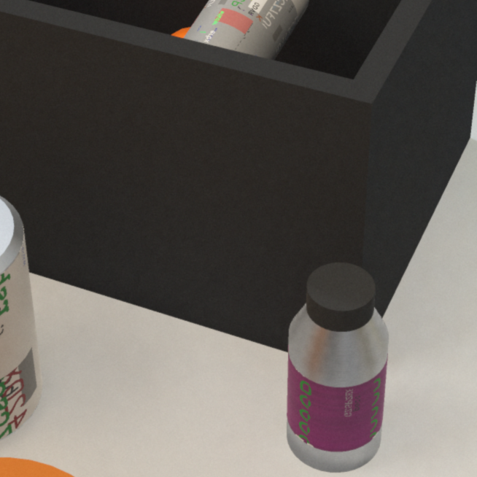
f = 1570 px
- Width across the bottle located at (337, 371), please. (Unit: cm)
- I'd say 4.4 cm.
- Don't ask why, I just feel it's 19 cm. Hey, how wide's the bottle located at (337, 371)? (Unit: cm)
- My estimate is 4.4 cm.
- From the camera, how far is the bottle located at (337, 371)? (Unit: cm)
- Looks like 68.7 cm.
